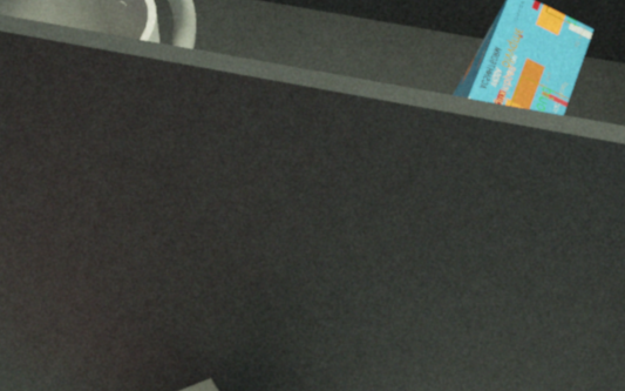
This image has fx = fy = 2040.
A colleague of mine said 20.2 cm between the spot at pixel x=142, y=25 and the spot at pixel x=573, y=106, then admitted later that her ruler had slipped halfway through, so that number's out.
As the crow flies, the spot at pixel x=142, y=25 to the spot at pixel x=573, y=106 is 20.7 cm.
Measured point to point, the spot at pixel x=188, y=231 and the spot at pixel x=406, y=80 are 29.1 cm apart.
